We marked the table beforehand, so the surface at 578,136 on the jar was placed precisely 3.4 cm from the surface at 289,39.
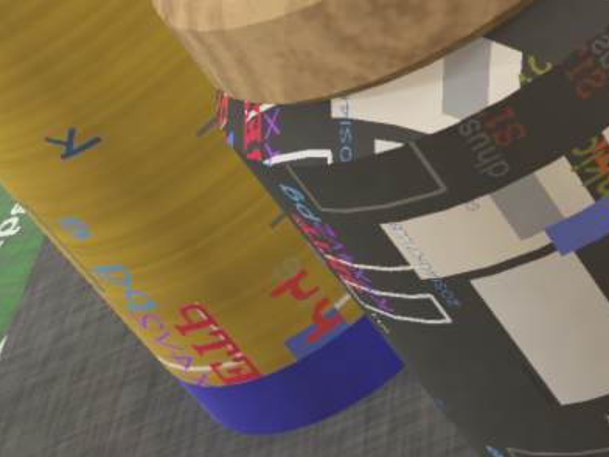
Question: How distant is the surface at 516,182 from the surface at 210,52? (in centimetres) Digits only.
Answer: 3.9

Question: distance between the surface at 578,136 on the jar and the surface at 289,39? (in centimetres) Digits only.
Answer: 3.4

